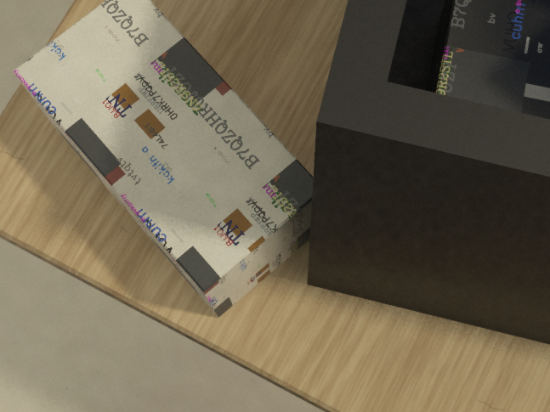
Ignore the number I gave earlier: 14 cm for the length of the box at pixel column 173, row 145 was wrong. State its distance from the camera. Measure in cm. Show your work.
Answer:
Real size ≈ 13.4 cm
Endpoints: (74, 25), (280, 263)
Size in pixels = sqrt((280 - 74)^2 + (263 - 25)^2) = 315 px
Focal length ≈ 930 px
Distance from the camera = focal length * real size / size in pixels = 930 * 13.4 / 315 = 39.6 cm
